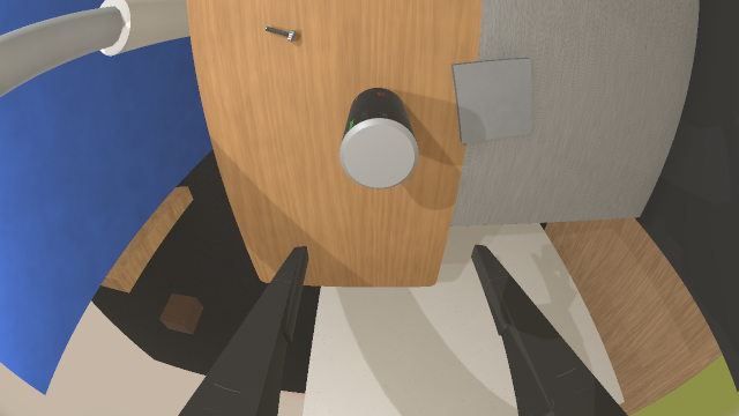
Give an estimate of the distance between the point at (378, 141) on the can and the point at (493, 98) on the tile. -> 18.1cm
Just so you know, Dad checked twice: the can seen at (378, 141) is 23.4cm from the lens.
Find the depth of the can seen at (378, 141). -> 23.4cm
